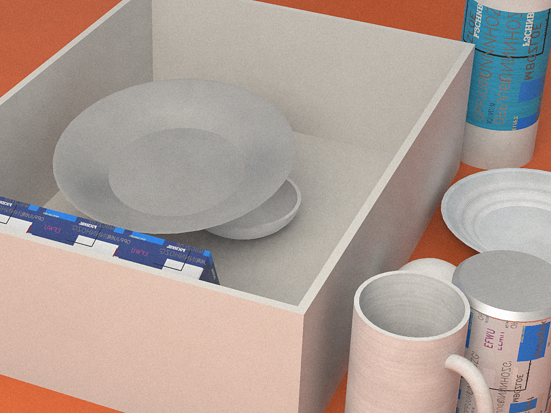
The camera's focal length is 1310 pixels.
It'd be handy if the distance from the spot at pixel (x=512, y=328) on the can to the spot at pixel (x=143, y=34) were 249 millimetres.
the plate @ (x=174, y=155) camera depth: 1011 millimetres.
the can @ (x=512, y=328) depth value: 795 millimetres.
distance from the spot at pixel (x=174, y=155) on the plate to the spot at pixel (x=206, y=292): 245 millimetres.
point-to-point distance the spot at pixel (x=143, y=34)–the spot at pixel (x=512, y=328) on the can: 513 millimetres.
